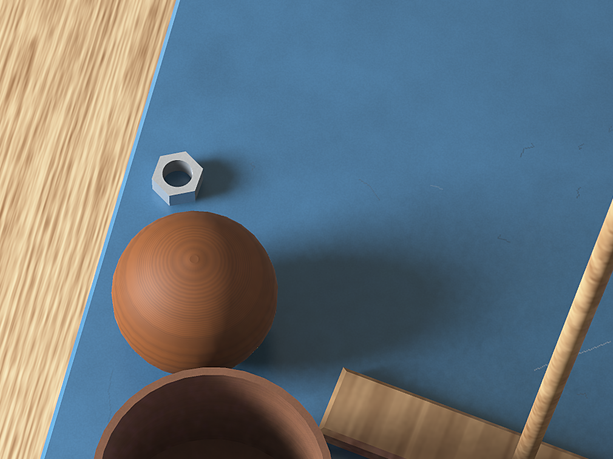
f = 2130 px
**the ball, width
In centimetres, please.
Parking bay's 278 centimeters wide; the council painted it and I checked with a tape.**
6.5 centimeters

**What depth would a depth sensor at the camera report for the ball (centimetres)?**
82 centimeters

